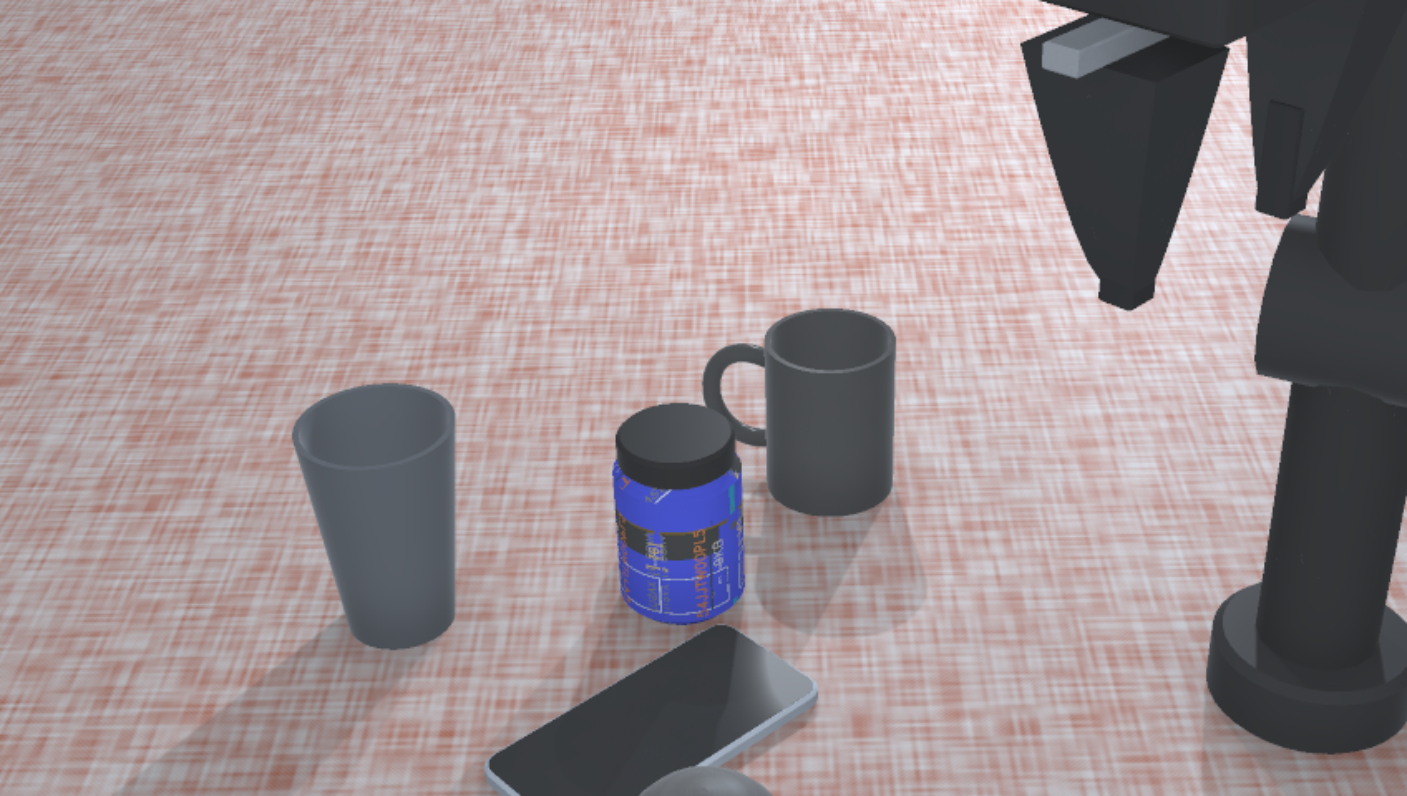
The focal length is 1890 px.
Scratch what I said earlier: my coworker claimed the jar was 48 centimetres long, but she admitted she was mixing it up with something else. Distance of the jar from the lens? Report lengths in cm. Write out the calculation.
Physical size ≈ 10.5 cm
Opposite edges: (674, 403), (683, 623)
Size in the image = sqrt((683 - 674)^2 + (623 - 403)^2) = 220 px
Depth = focal length * physical size / size in the image = 1890 * 10.5 / 220 = 90.2 cm
